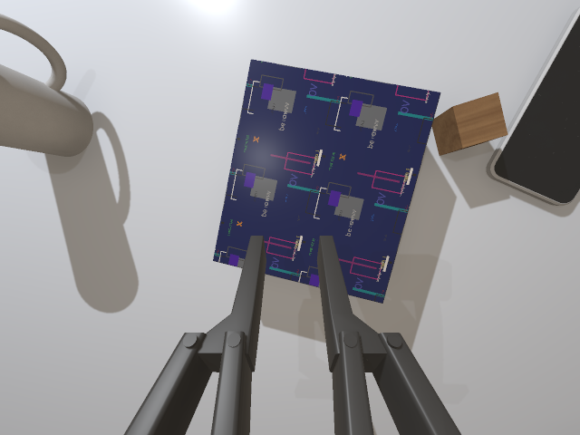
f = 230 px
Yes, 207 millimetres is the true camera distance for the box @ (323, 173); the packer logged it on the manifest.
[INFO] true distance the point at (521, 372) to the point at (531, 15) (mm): 392
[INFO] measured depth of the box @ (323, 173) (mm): 207
